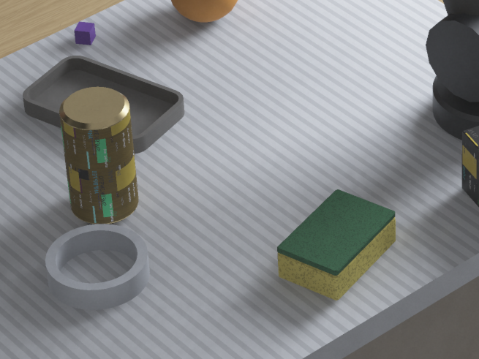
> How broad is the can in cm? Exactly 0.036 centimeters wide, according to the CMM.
About 6 centimeters, going by the photo. Is 0.036 centimeters a typo?
